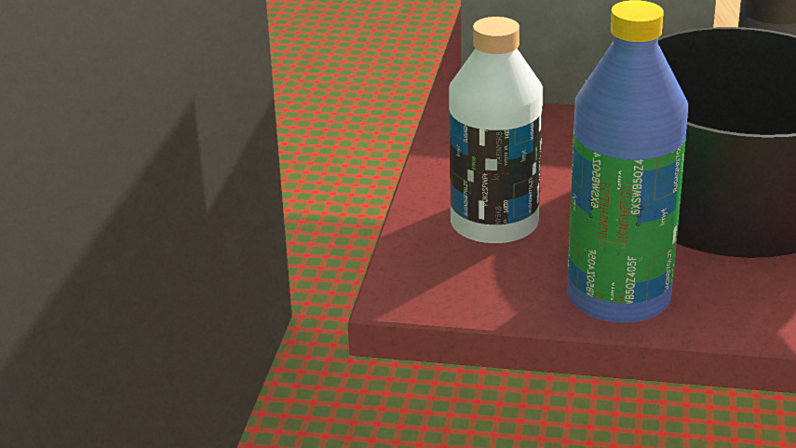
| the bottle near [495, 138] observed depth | 894 millimeters |
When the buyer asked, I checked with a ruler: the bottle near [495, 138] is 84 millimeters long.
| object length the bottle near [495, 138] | 84 millimeters |
